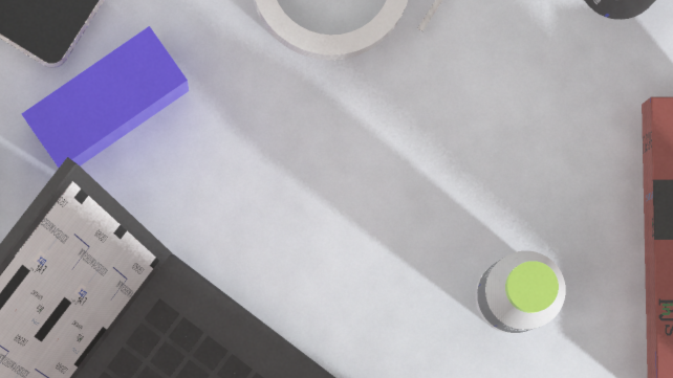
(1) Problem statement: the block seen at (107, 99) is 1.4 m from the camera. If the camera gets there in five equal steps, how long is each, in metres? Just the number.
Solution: 0.28
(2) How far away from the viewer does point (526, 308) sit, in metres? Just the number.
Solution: 1.34
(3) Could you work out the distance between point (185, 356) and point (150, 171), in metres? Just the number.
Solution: 0.11
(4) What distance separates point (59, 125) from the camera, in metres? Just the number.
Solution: 1.4
